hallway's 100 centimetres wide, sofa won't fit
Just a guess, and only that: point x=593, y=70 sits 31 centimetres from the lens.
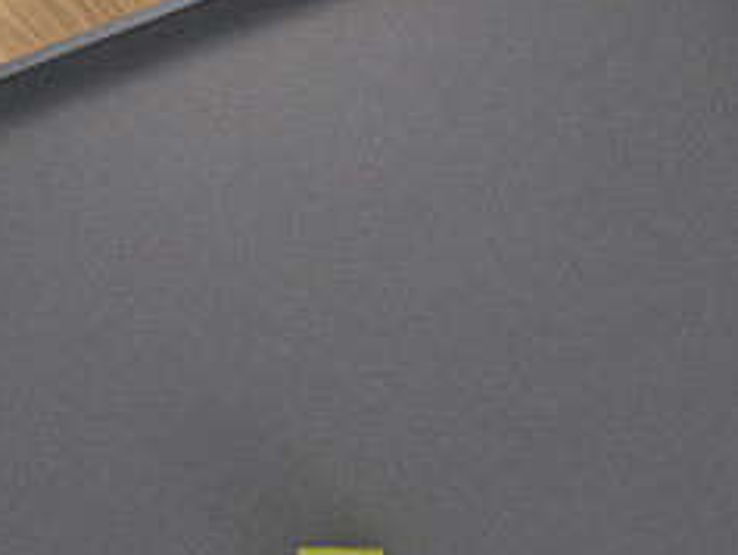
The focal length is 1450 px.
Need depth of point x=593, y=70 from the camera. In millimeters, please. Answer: 400
